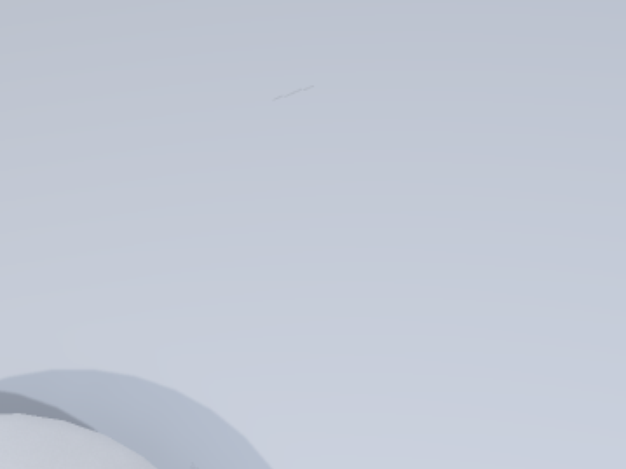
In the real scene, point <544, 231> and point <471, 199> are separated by 3 centimetres, point to point.
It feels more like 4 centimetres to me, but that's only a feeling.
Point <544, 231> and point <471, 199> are 3 centimetres apart.
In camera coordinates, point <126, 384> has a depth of 37 centimetres.
